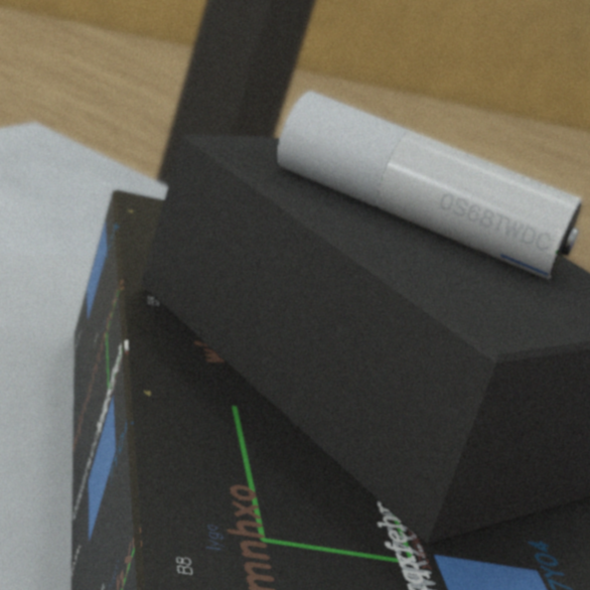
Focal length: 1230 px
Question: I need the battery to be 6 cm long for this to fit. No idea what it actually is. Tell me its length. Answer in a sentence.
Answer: The true length of the battery, not its pixel size, is 5.1 cm.

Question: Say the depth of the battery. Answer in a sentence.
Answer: The depth of the battery is 20.1 cm.

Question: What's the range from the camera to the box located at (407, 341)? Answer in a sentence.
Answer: The distance from the camera to the box located at (407, 341) is 17.8 cm.

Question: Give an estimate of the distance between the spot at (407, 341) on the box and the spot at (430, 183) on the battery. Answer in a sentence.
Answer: From the spot at (407, 341) on the box to the spot at (430, 183) on the battery it is 3.2 cm.

